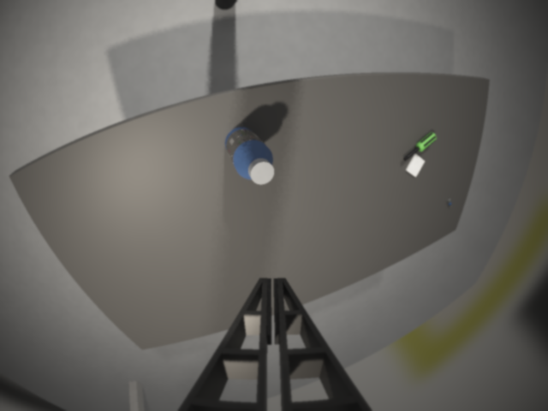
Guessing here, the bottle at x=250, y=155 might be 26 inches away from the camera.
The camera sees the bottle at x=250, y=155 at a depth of 12.4 inches.
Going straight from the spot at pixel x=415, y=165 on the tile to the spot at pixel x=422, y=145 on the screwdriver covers 2.6 inches.
